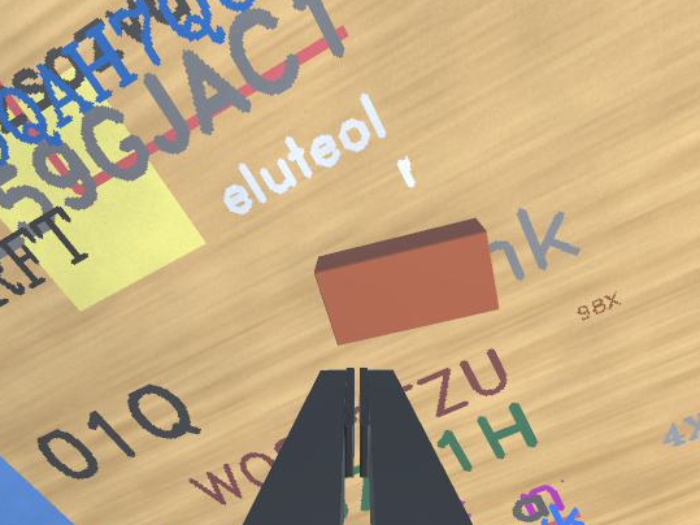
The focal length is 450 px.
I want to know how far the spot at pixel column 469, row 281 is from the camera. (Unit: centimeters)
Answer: Approx. 12.4 centimetres.
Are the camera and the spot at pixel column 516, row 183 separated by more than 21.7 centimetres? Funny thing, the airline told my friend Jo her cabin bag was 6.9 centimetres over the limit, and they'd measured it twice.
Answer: Nope.
